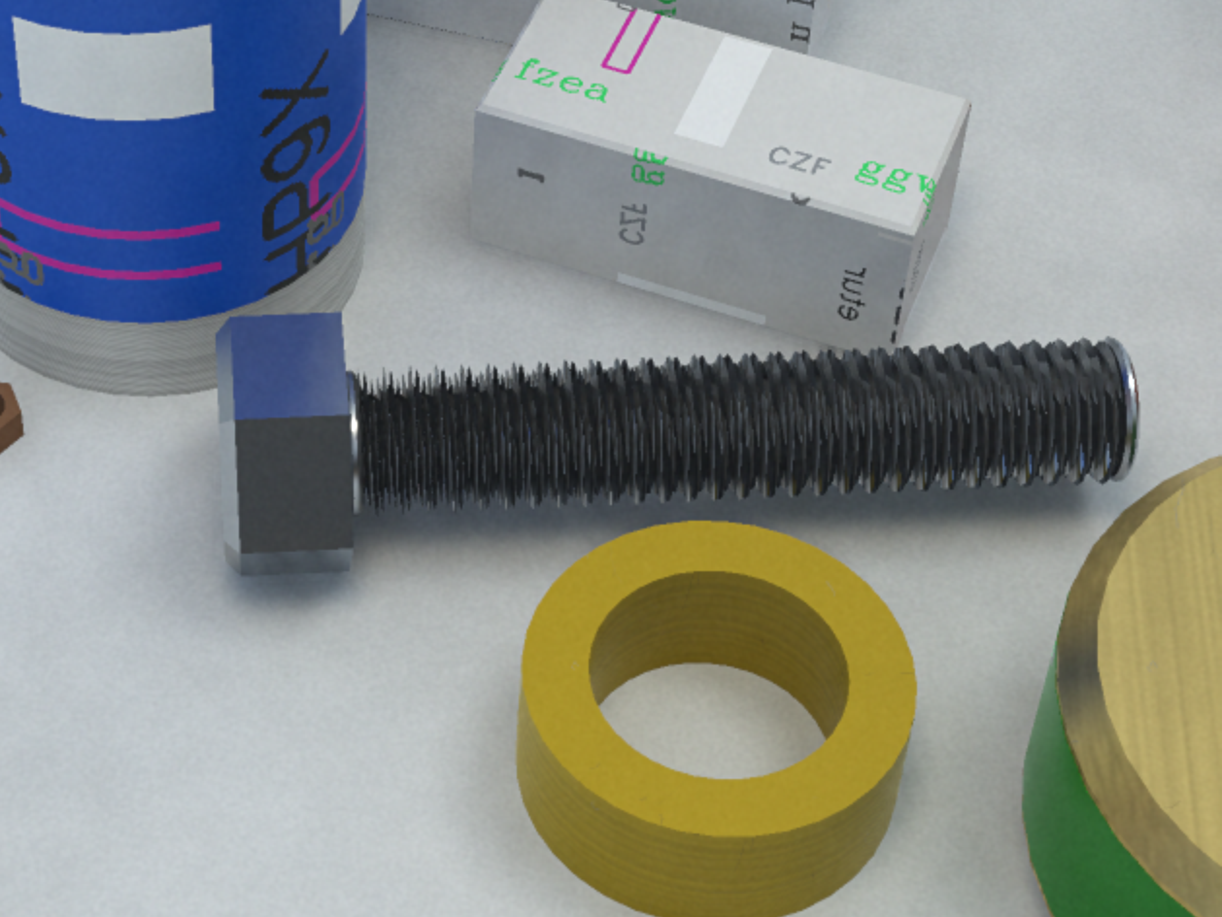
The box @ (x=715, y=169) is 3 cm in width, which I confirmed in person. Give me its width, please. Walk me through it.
Real size = 3.0 cm (as stated)
So the width is 3.0 cm.
